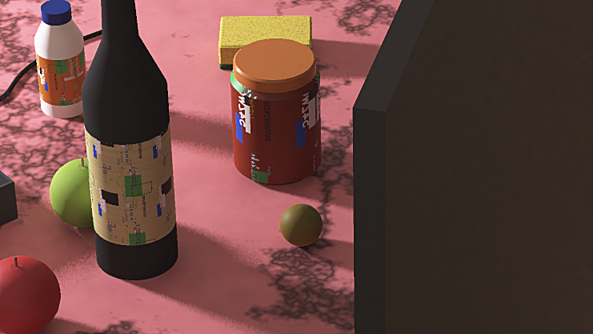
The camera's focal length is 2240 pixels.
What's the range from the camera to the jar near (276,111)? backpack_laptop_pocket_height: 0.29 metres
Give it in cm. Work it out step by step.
Actual size ≈ 14.1 cm
Edge pixels: (274, 38), (277, 184)
Apparent size = √((277 − 274)² + (184 − 38)²) = 146 px
Distance = focal length × actual size ÷ apparent size = 2240 × 14.1 ÷ 146 = 216.3 cm
